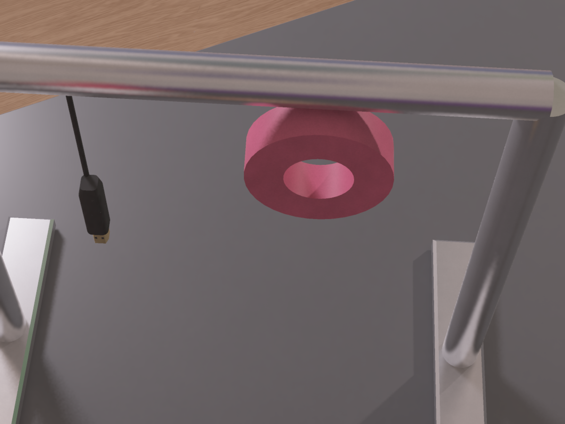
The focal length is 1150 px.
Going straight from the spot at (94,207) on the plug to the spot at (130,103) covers 26.1 cm.
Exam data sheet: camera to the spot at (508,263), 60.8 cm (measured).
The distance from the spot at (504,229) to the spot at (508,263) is 3.7 cm.
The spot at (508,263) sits 60.8 cm from the camera.
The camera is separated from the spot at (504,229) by 57.7 cm.
